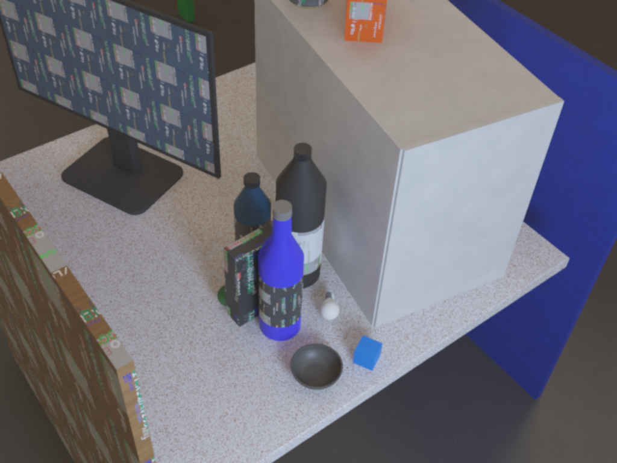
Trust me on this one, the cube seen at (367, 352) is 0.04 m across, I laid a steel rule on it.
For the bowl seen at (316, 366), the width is 0.09 m.
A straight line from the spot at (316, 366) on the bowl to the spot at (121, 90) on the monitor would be 0.62 m long.
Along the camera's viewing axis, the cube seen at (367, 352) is 1.3 m out.
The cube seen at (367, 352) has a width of 0.04 m.
